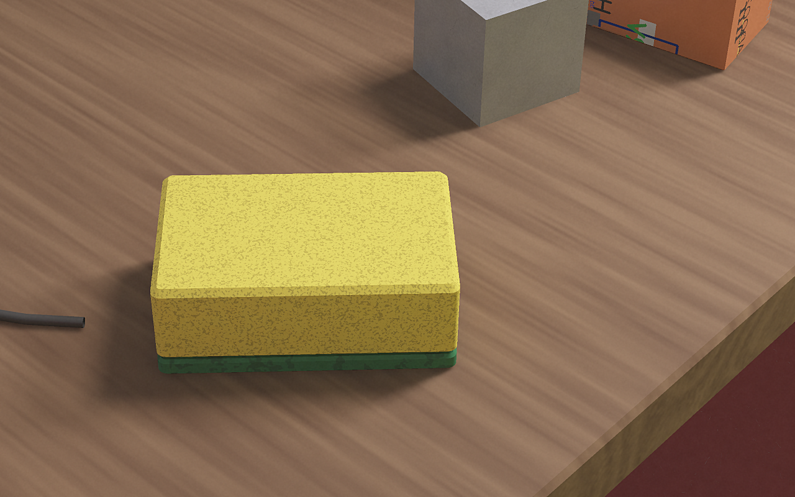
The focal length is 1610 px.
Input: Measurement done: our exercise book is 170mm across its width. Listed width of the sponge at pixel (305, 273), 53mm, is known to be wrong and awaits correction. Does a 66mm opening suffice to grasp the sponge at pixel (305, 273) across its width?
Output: nope
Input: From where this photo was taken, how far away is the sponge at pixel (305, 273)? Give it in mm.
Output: 484mm
